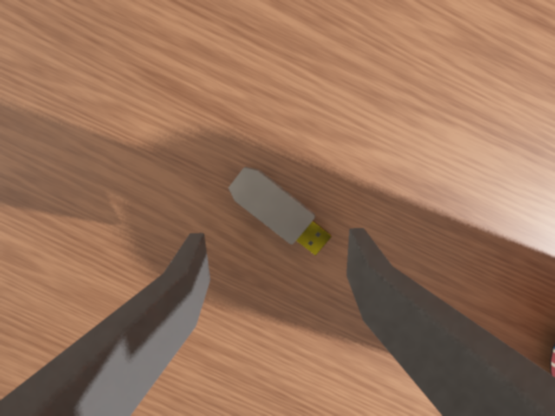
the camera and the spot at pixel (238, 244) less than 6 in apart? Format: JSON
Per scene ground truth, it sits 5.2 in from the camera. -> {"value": true}
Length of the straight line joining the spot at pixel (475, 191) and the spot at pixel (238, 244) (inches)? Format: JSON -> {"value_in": 3.7}
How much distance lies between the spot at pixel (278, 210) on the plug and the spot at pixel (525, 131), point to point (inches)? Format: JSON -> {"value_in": 3.8}
